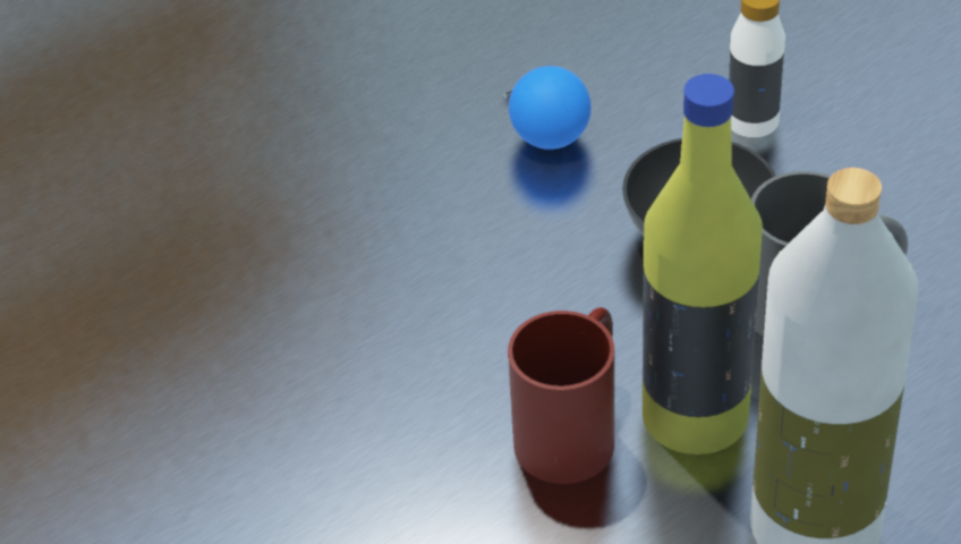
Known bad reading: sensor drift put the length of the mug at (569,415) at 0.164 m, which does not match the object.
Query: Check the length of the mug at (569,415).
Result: 0.12 m
